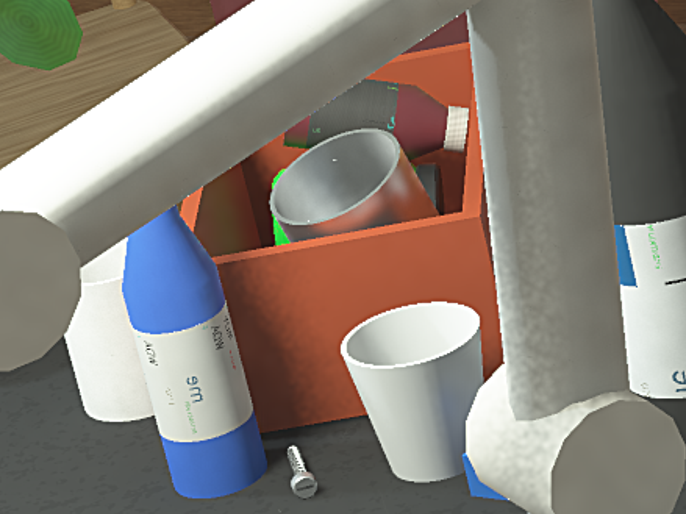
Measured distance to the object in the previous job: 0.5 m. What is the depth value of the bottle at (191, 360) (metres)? 2.7 m
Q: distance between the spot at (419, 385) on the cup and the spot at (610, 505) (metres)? 0.3 m
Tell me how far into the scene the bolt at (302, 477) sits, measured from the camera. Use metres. 2.7 m
